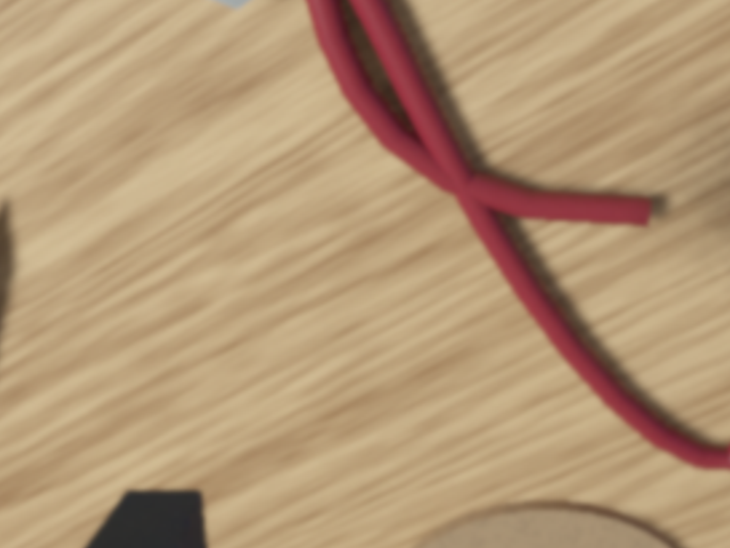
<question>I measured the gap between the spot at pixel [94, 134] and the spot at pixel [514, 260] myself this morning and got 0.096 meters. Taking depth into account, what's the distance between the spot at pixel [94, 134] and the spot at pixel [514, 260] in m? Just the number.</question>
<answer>0.096</answer>
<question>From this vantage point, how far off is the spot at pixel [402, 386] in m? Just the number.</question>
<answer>0.289</answer>
